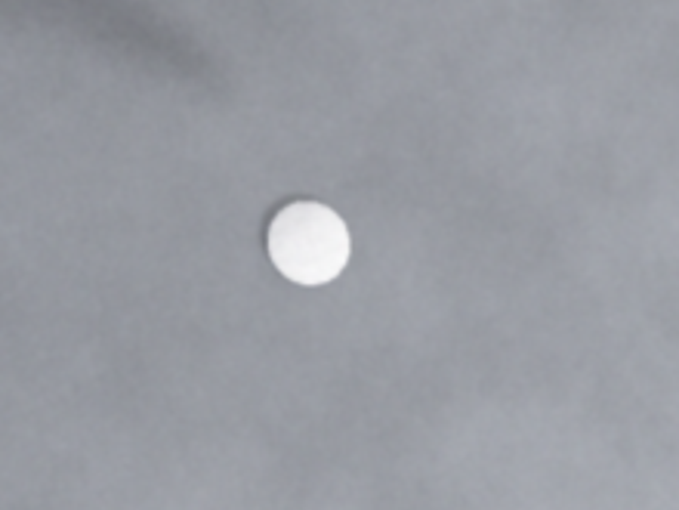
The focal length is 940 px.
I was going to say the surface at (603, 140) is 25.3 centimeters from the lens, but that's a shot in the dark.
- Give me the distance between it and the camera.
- Roughly 26.1 centimeters.
